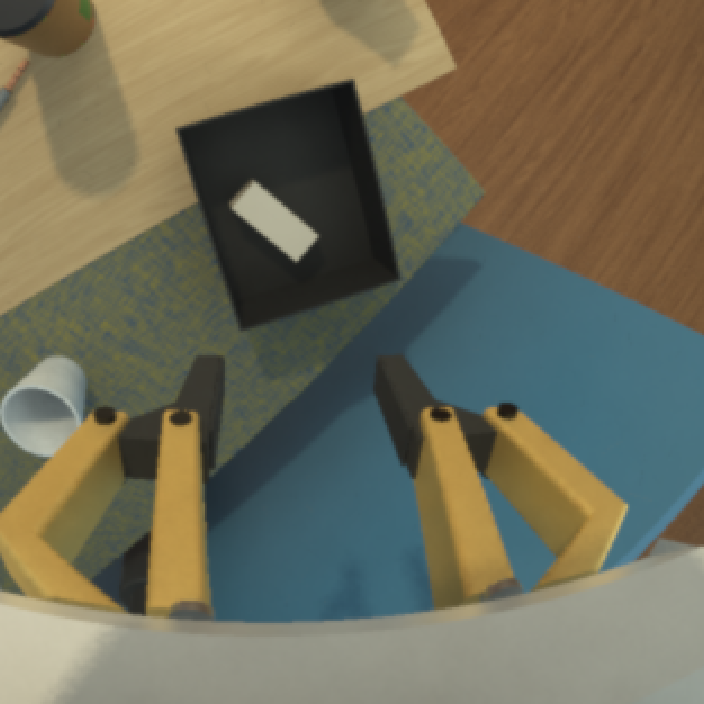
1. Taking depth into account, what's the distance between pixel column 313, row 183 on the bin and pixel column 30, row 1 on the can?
About 27 centimeters, straight-line.
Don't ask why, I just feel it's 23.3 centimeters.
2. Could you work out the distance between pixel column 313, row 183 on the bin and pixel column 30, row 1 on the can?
I'd say 27 centimeters.
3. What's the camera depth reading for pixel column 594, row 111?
Depth: 118.9 centimeters.
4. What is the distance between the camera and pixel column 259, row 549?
That's 59.4 centimeters.
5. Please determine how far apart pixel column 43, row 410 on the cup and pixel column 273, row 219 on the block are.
I'd say 28.1 centimeters.
